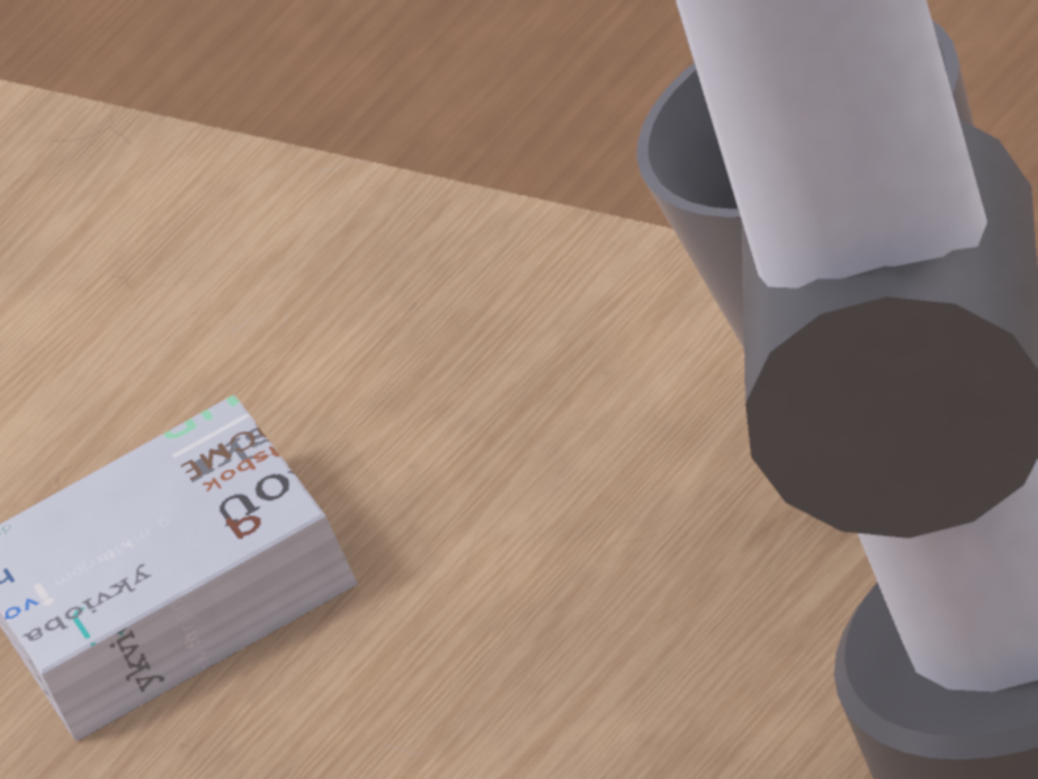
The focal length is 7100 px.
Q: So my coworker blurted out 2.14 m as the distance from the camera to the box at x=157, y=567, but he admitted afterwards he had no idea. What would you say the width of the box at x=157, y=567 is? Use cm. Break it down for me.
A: Distance ≈ 190.3 cm
Edges: (15, 646), (302, 485)
Size in the image = sqrt((302 - 15)^2 + (646 - 485)^2) = 329 px
Actual size = distance * size in the image / focal length = 190.3 * 329 / 7100 = 8.8 cm
